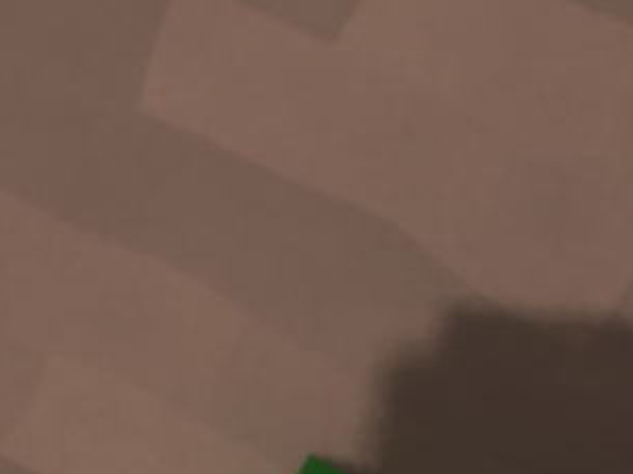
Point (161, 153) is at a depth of 150mm.
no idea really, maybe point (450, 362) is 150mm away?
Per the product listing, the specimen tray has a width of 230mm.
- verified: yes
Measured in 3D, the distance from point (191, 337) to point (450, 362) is 28mm.
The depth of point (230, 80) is 145mm.
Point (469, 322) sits 147mm from the camera.
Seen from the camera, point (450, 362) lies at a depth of 149mm.
